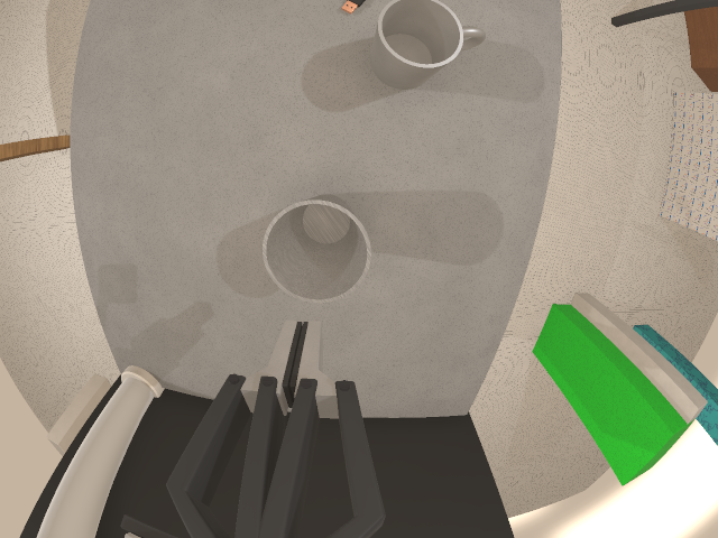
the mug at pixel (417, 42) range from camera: 232 millimeters.
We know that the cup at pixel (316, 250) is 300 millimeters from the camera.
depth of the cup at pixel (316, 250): 300 millimeters.
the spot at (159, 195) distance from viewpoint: 290 millimeters.
